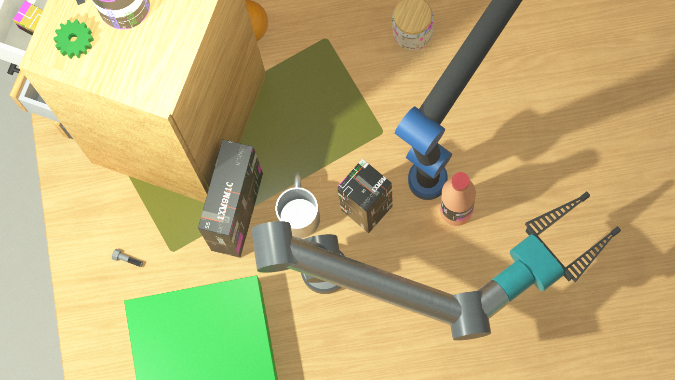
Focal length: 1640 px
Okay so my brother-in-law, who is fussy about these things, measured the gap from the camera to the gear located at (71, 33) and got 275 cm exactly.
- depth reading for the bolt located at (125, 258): 333 cm
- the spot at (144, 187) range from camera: 338 cm
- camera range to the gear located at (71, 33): 275 cm
